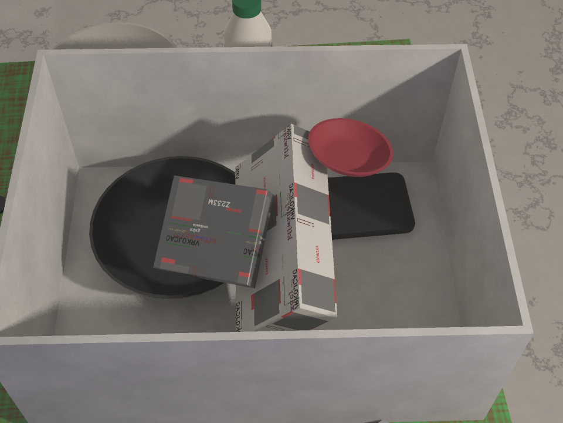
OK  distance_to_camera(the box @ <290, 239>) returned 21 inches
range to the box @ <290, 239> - 21 inches
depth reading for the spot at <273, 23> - 74 inches
